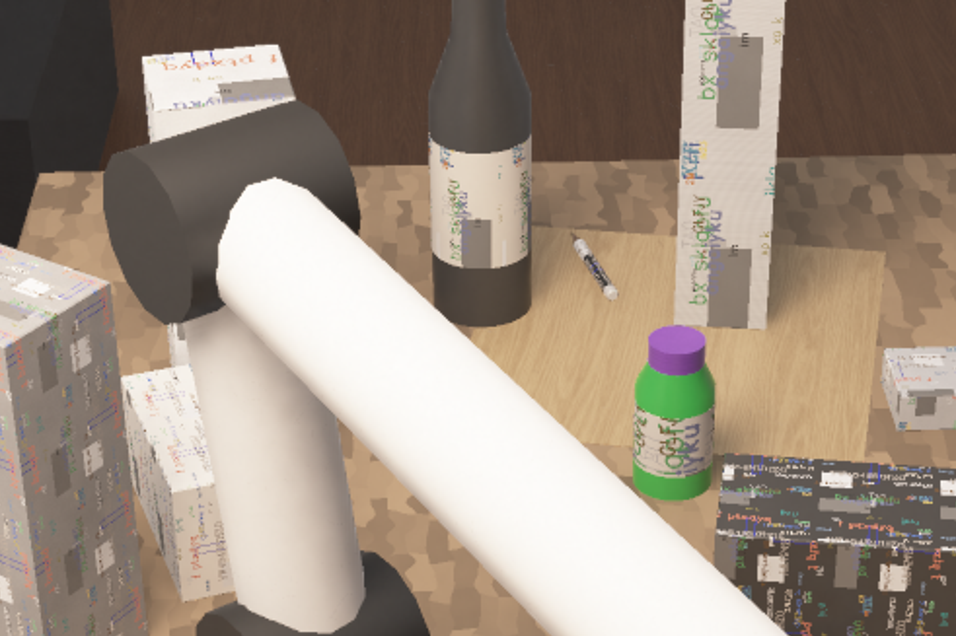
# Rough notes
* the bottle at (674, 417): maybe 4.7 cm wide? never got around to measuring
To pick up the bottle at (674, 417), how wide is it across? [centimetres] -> 4.1 cm
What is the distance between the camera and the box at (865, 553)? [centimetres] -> 116.7 cm
